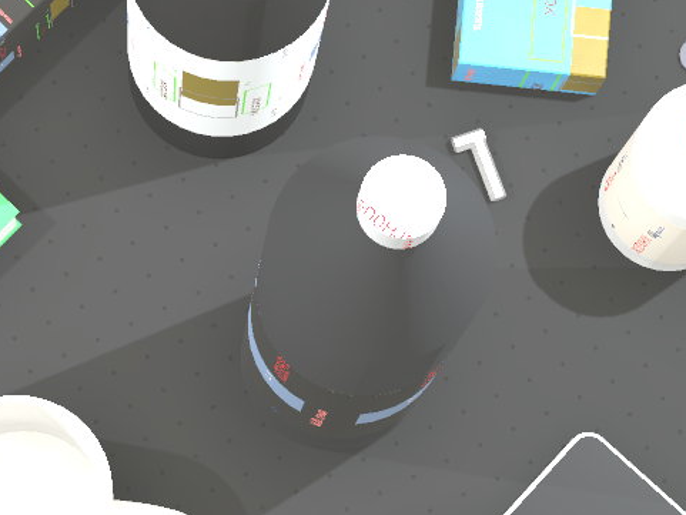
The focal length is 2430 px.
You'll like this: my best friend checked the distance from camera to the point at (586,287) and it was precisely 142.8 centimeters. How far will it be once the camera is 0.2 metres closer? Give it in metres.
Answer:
1.228 metres.
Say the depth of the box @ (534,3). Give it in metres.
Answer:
About 1.427 metres.
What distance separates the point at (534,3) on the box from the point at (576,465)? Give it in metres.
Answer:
About 0.268 metres.
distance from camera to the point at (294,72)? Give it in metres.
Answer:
About 1.311 metres.
